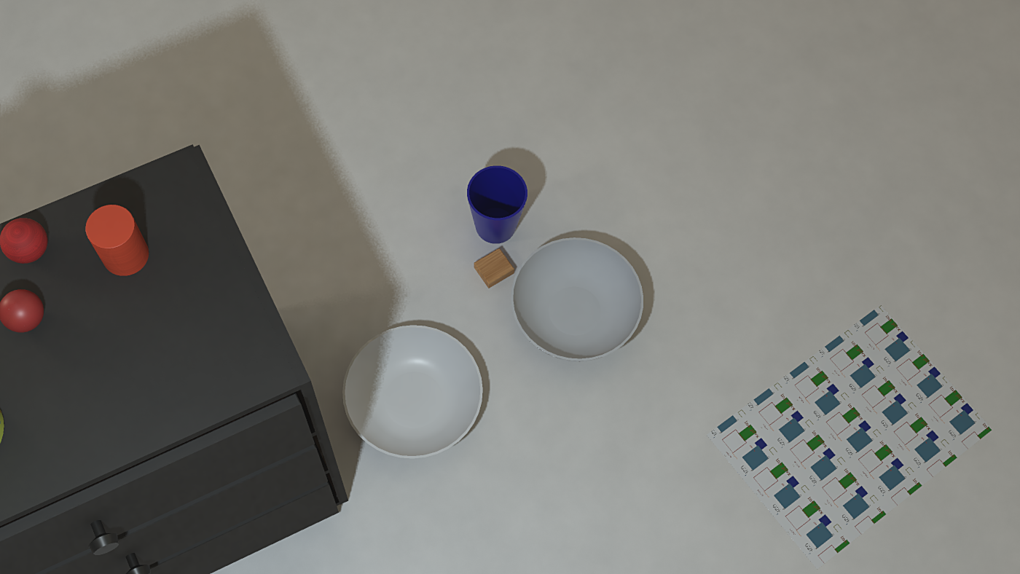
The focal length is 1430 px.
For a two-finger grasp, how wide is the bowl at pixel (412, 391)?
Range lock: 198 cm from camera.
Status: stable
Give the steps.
Distance ≈ 198.0 cm (your figure)
Opposite edges: (350, 422), (474, 360)
Size in the image = √((474 − 350)² + (422 − 360)²) = 139 px
Physical size = distance × size in the image / focal length = 198.0 × 139 / 1430 = 19.2 cm
